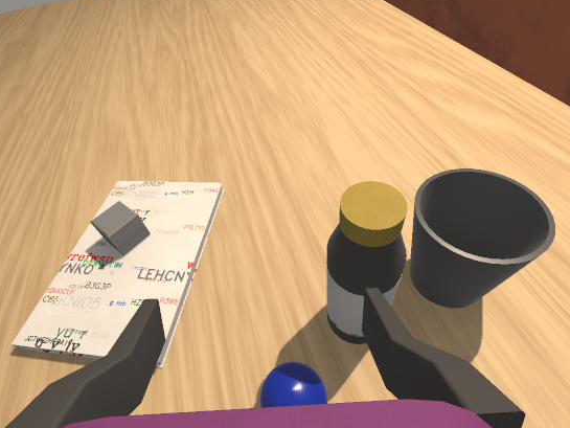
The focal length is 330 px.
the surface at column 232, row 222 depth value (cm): 31.6
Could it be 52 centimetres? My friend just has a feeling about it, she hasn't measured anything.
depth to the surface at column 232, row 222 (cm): 31.6
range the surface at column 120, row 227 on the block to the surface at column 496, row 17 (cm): 67.5
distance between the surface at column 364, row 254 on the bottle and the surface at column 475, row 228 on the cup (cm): 13.5
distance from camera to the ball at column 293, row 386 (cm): 18.2
